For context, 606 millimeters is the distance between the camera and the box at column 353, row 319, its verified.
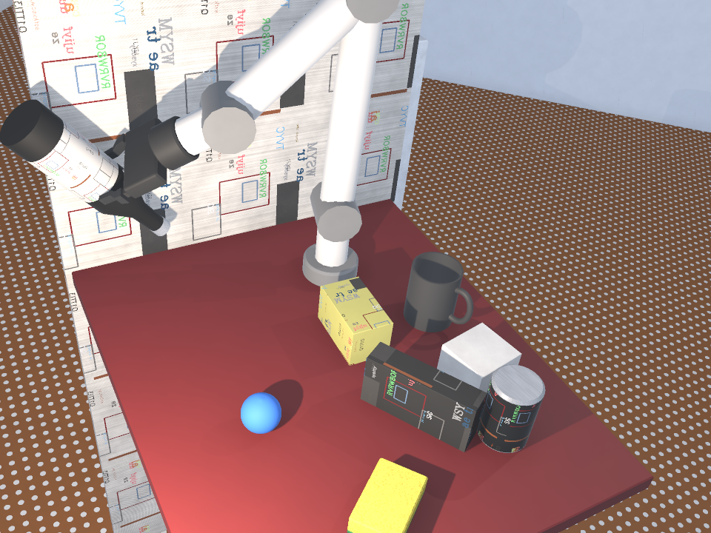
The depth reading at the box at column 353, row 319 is 606 millimeters.
